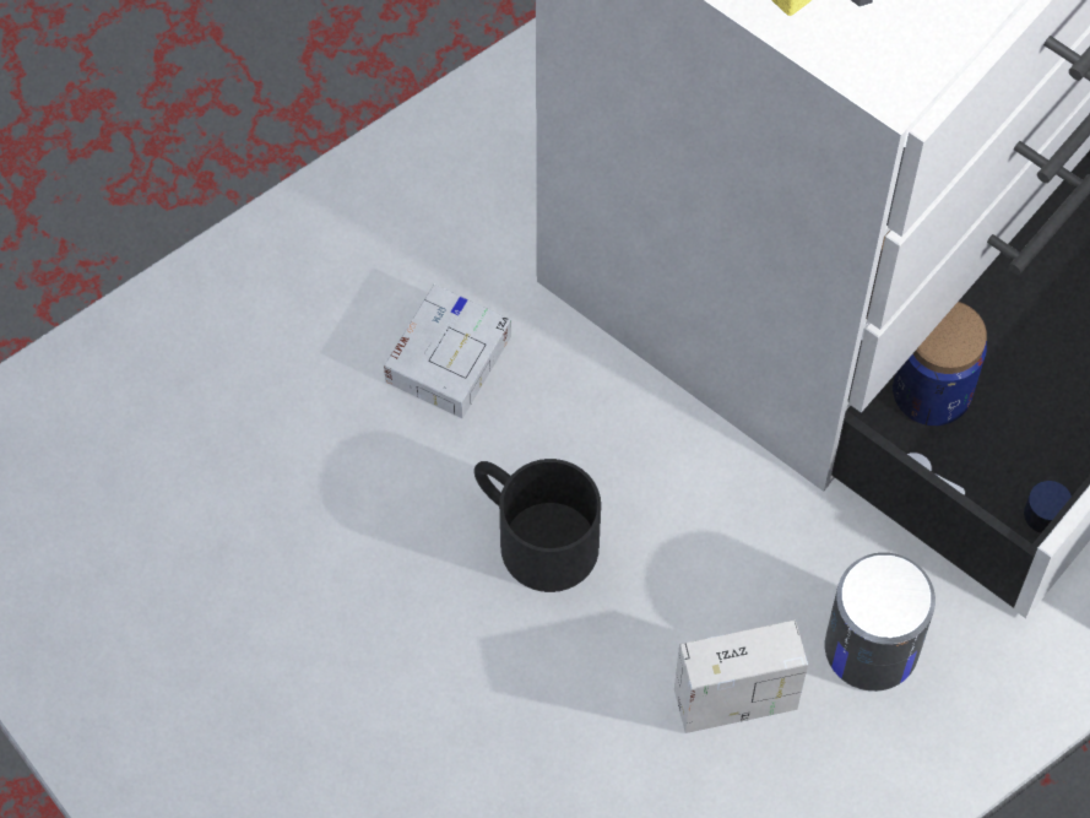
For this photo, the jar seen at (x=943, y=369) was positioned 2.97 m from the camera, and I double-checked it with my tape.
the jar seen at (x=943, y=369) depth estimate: 2.97 m
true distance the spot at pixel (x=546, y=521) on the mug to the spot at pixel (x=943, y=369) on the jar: 0.44 m
